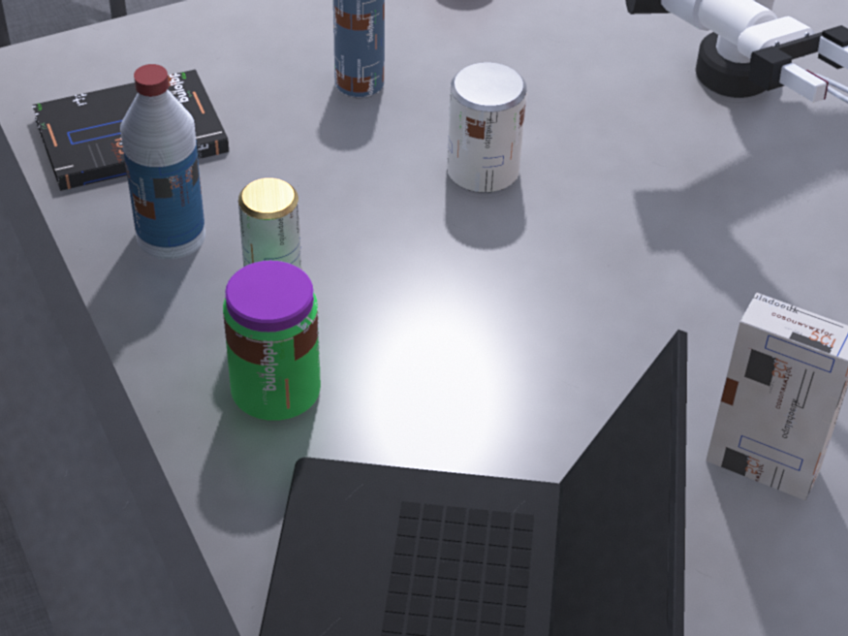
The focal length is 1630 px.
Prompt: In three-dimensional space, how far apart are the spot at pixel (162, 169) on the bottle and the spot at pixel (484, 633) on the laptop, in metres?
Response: Approximately 0.53 metres.

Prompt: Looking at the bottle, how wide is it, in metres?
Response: 0.07 metres or so.

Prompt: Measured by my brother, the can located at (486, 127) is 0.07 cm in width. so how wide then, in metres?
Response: It looks closer to 0.07 metres, so I'd double-check that 0.07 cm.

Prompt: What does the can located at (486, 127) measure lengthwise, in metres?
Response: Maybe 0.13 metres.

